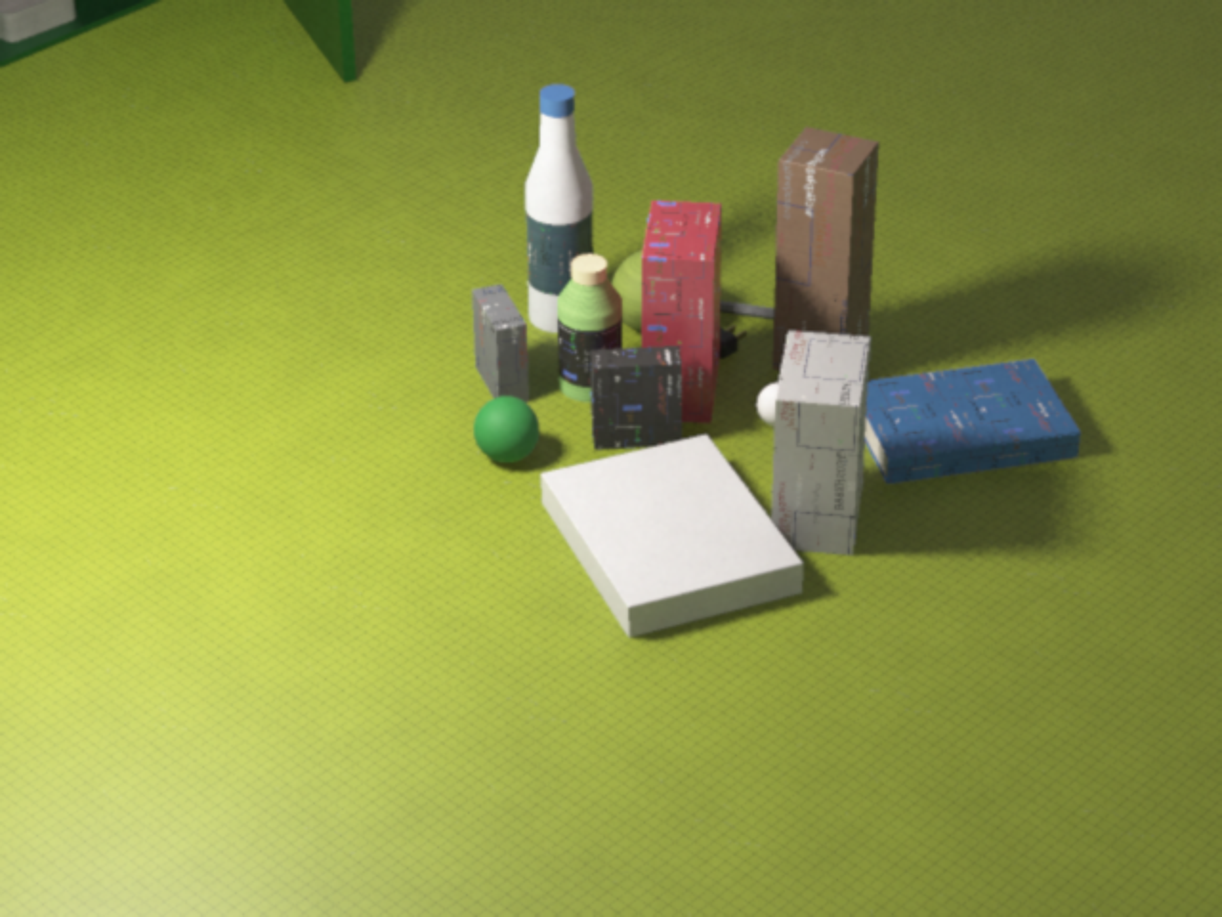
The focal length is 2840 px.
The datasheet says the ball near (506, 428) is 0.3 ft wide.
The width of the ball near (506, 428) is 0.3 ft.
